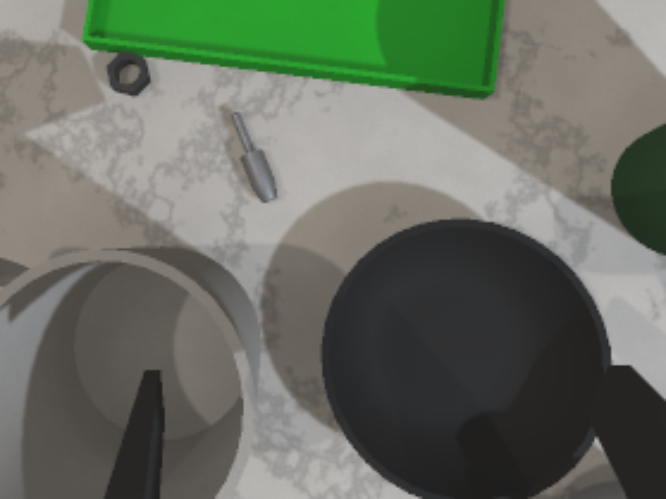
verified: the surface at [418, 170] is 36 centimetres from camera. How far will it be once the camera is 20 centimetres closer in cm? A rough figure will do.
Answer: 16 centimetres
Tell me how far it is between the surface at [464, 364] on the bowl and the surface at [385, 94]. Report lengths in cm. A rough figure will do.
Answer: about 15 centimetres
